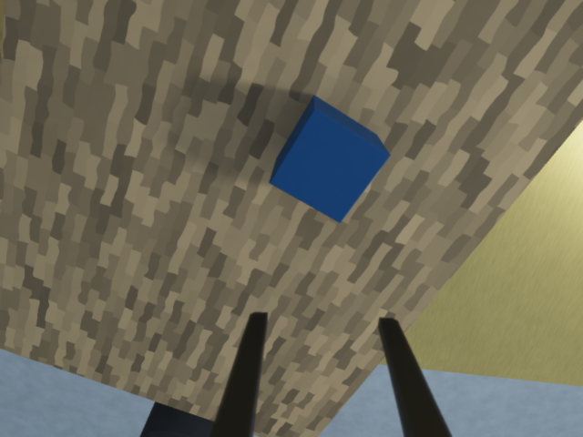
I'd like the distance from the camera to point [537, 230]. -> Close to 29.8 cm.
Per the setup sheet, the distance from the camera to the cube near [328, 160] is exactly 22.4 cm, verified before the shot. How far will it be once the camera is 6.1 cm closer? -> That comes to 16.3 cm.
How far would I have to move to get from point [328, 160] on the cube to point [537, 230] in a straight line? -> Straight line: 20.1 cm.
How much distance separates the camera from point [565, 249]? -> The camera is 30.5 cm from point [565, 249].
